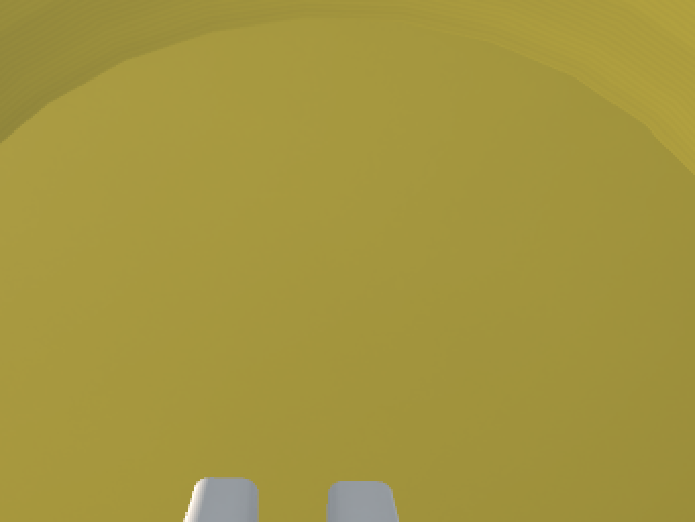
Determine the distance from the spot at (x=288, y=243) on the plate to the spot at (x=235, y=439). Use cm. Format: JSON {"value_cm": 3.3}
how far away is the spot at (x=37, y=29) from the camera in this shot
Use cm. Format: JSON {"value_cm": 10.3}
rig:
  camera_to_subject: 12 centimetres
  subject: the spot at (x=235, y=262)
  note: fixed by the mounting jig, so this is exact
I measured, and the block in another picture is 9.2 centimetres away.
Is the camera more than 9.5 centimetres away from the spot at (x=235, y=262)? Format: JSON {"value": true}
